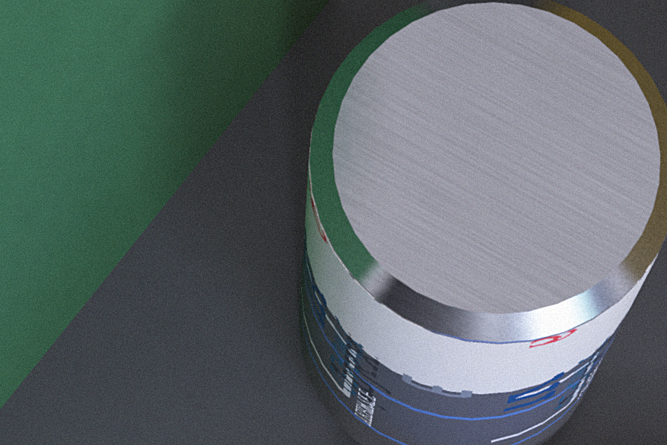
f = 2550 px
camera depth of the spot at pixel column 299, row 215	0.573 metres
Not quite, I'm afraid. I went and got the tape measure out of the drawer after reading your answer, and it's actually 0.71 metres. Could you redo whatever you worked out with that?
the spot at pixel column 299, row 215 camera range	0.71 metres
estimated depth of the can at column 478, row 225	0.552 metres
